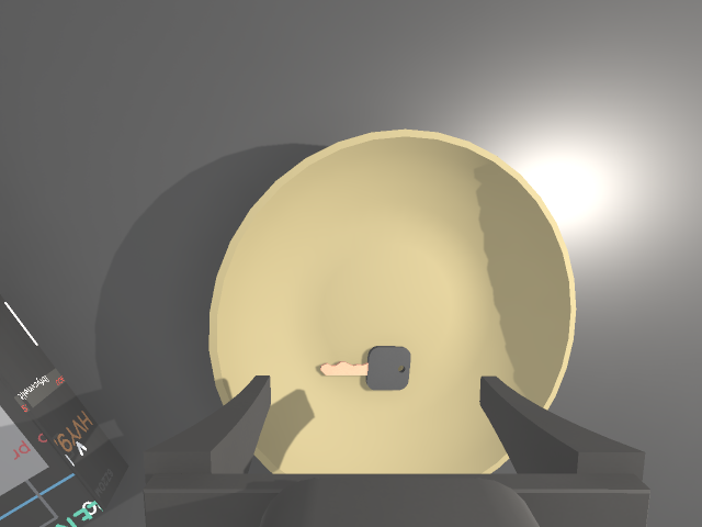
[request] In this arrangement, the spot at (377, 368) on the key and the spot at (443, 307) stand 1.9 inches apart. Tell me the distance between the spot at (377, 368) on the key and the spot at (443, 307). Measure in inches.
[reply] 1.9 inches, going by the figure you gave.
